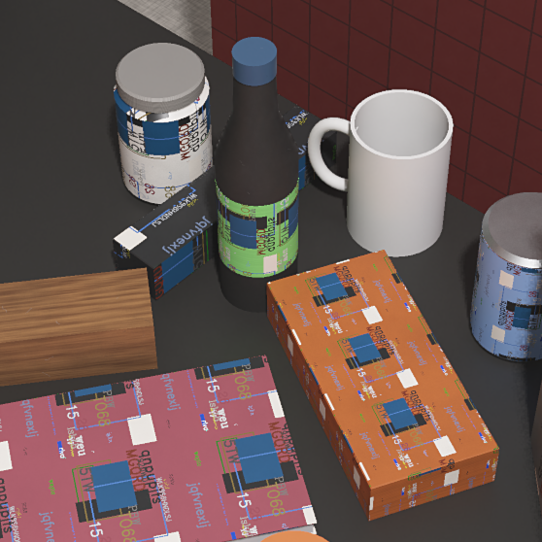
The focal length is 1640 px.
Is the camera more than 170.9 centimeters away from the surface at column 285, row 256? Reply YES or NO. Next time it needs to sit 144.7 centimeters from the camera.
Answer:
NO.
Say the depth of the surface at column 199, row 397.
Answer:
117.5 centimeters.
